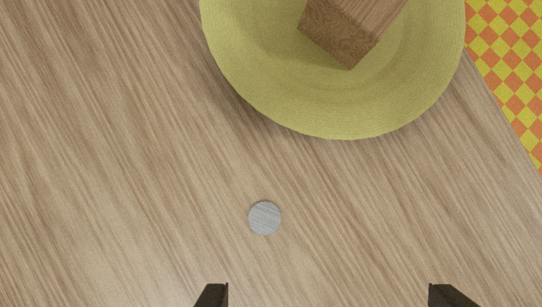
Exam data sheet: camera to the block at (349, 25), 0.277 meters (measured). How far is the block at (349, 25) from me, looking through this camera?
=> The camera is 0.277 meters from the block at (349, 25).
